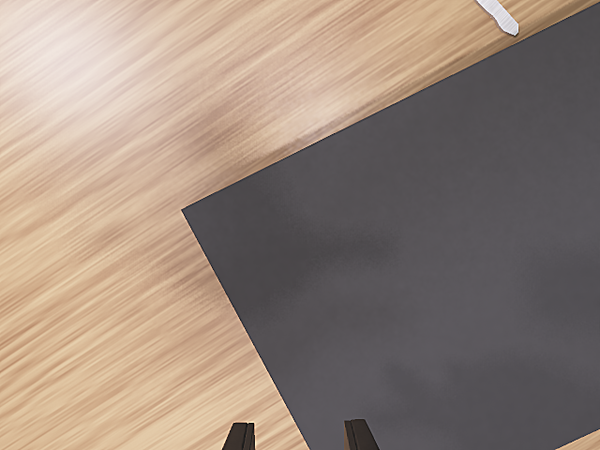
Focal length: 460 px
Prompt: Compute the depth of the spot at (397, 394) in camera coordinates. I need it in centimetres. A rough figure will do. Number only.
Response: 25

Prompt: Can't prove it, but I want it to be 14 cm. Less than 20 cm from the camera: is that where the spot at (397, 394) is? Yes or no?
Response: No

